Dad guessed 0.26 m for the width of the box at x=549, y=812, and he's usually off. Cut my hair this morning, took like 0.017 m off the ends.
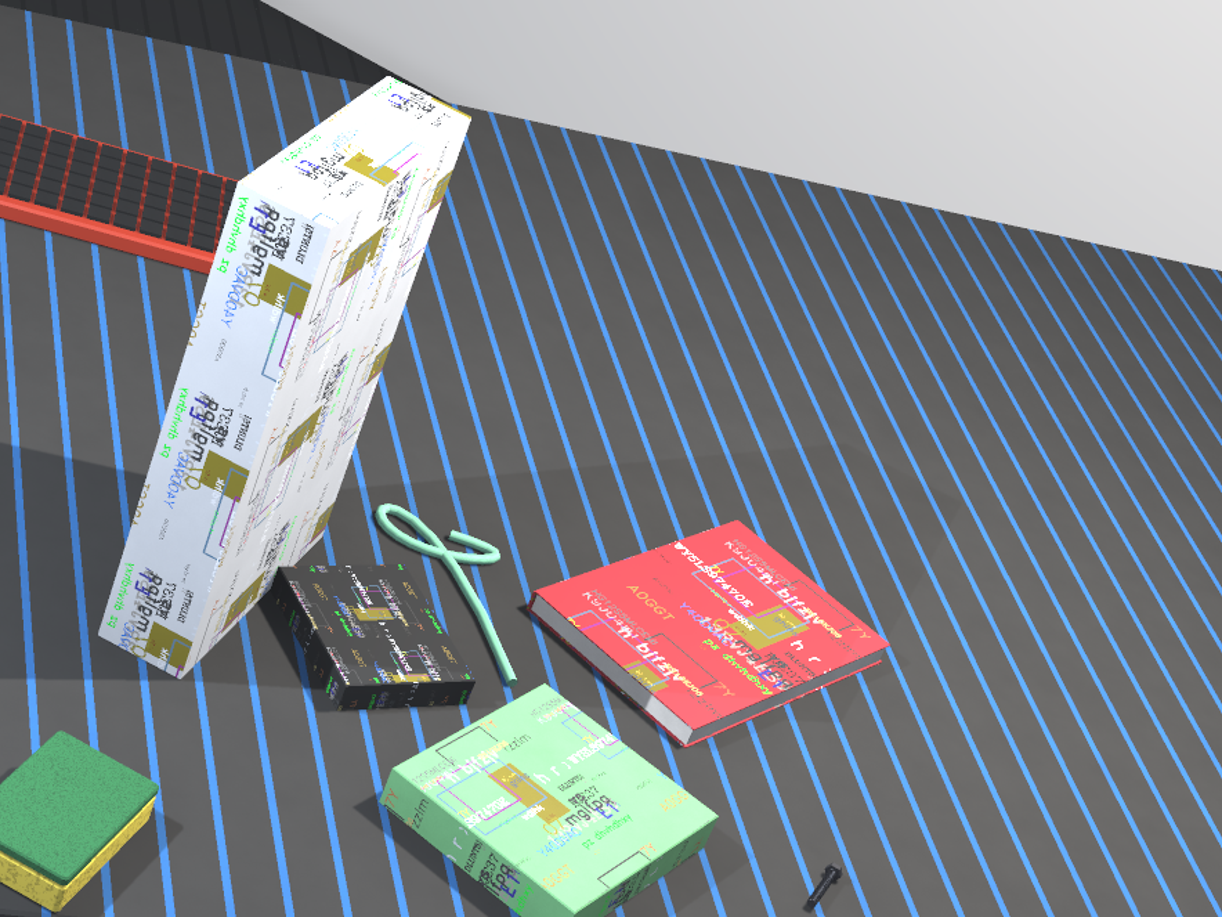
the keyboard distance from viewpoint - 2 m
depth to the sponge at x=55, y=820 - 1.45 m
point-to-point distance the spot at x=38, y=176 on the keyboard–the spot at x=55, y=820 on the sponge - 0.7 m
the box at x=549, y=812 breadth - 0.14 m
